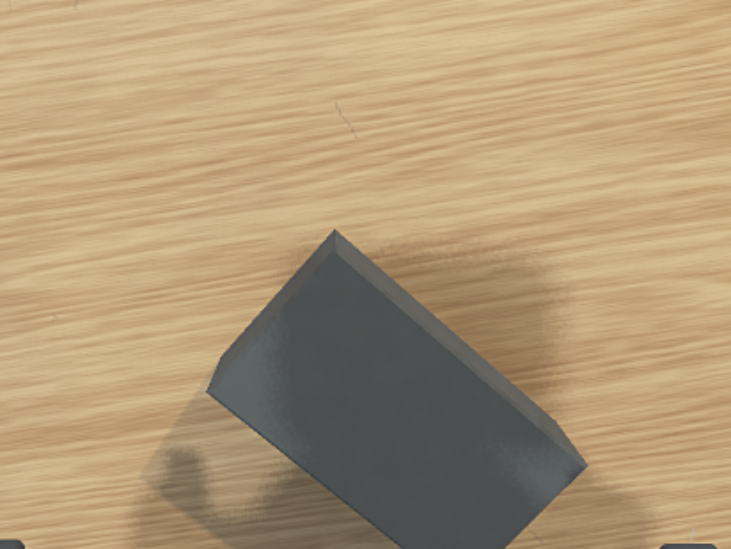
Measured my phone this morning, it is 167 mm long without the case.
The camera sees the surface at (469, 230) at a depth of 165 mm.
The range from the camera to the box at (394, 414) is 149 mm.
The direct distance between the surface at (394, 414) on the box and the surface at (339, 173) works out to 53 mm.
